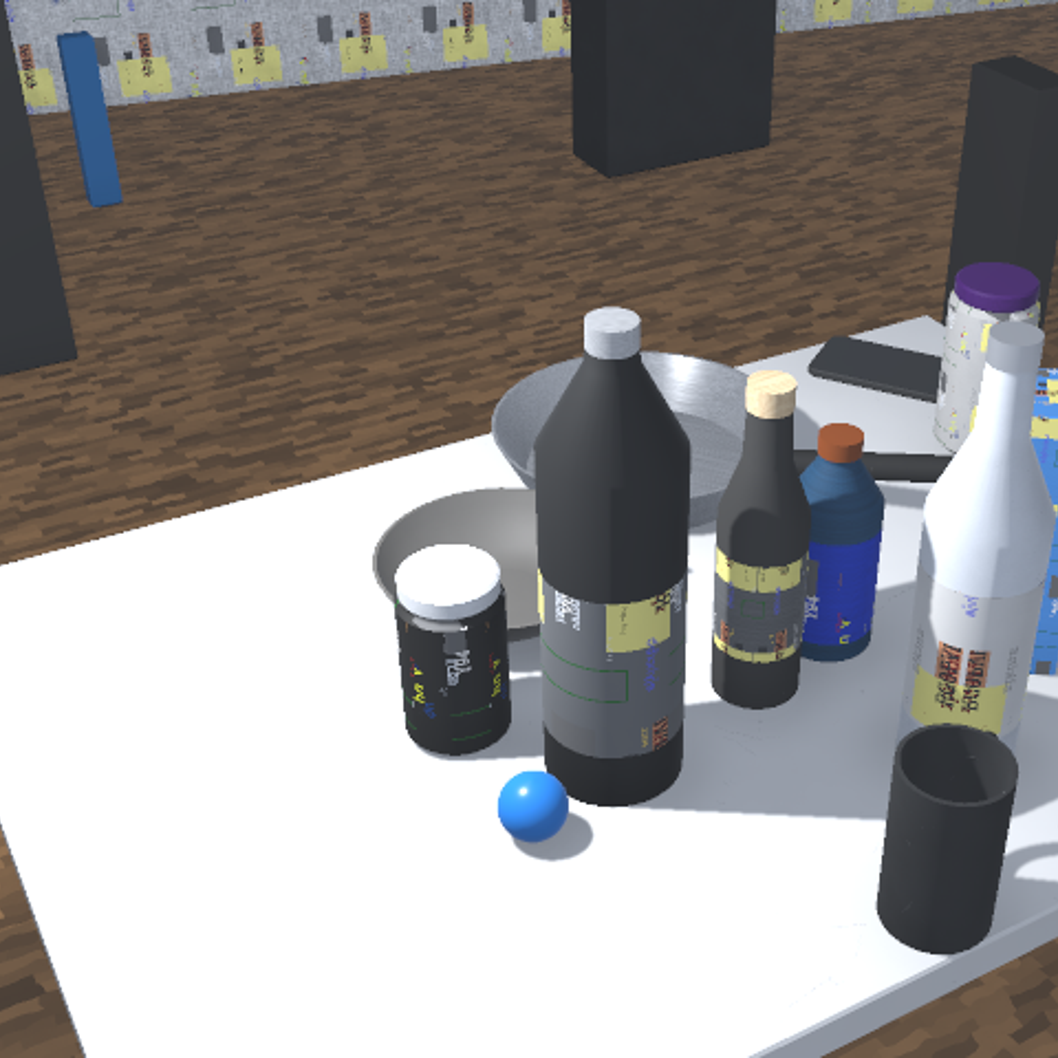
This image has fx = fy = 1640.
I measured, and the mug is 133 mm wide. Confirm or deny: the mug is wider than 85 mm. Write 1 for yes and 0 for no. 1
